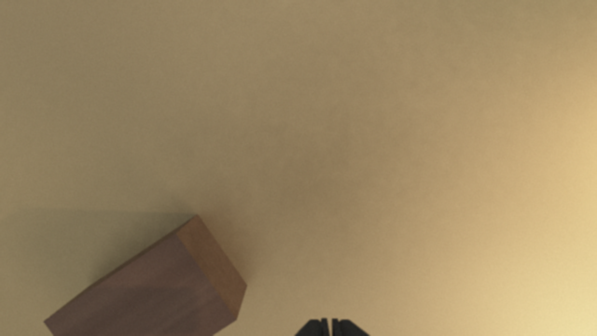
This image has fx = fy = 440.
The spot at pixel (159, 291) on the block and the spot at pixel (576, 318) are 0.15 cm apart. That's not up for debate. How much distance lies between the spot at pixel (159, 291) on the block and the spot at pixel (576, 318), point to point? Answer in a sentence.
0.15 cm can't be right. It looks like about 0.15 metres.
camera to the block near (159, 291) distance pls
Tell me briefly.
Approximately 0.13 metres.
